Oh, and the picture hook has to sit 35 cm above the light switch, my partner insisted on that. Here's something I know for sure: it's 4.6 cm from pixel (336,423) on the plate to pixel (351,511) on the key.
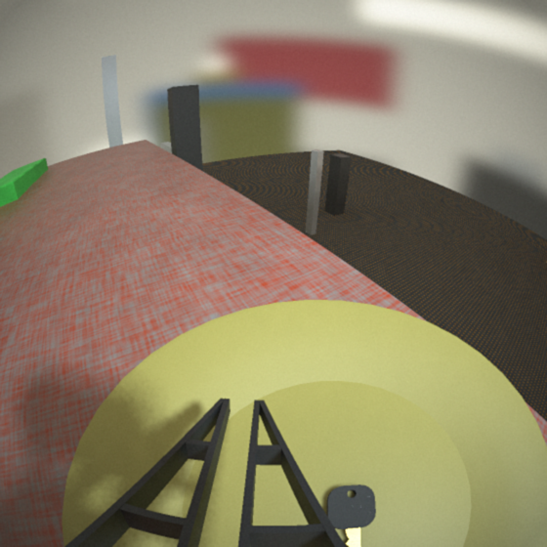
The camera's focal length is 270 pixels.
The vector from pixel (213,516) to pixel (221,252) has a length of 21.1 cm.
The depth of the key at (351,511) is 7.8 cm.
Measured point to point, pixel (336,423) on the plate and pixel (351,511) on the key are 4.6 cm apart.
